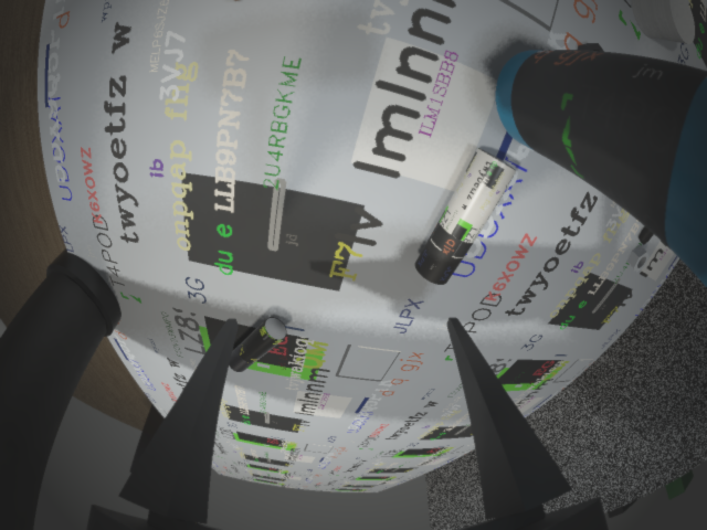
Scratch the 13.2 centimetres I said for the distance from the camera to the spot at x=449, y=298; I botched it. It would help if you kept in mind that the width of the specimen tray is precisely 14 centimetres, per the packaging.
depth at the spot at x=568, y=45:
7.8 centimetres
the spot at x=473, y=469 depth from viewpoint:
67 centimetres
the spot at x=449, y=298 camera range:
17.7 centimetres
